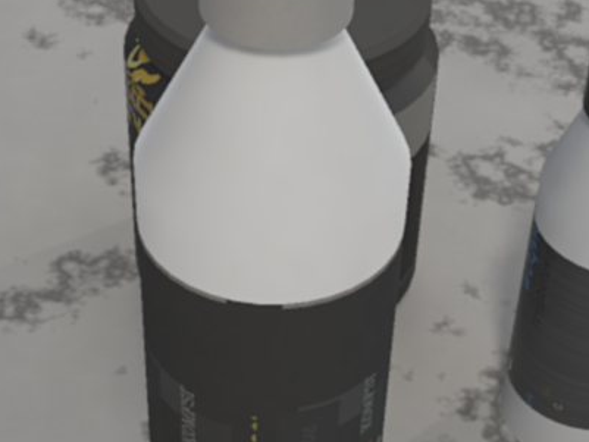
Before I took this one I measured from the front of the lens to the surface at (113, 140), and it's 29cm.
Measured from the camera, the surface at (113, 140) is 29cm away.
